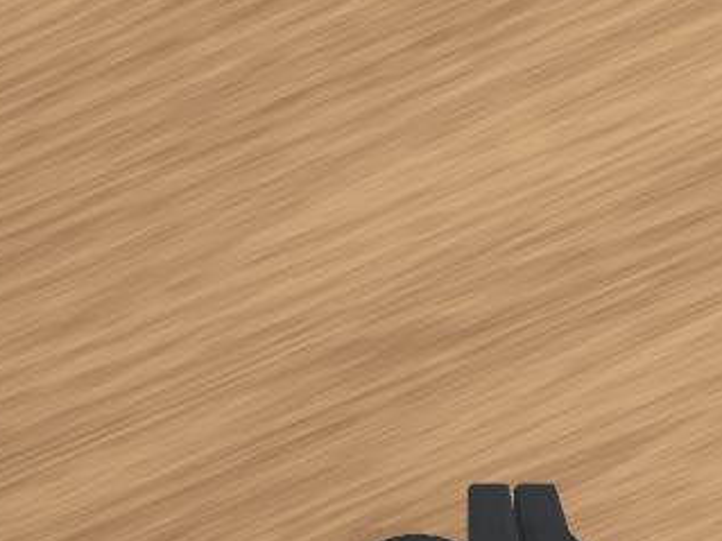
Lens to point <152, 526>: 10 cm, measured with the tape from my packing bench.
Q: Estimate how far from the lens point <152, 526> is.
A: Depth: 10 cm.
